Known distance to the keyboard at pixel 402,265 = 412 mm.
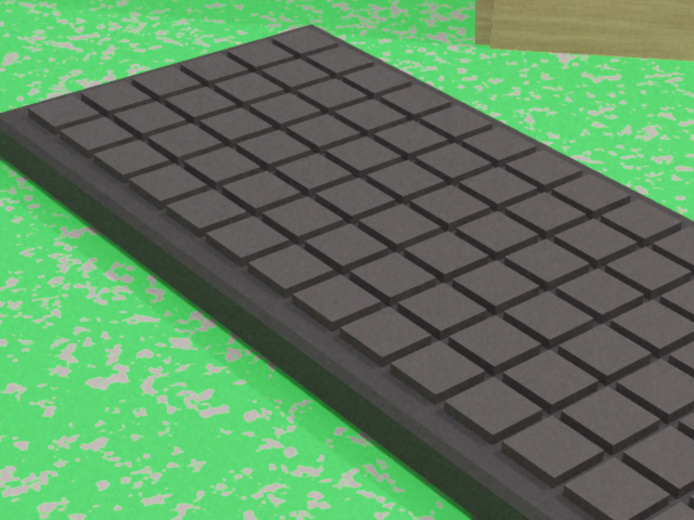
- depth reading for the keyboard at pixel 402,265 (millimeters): 412
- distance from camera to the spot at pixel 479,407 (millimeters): 360
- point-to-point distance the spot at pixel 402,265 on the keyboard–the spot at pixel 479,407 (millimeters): 64
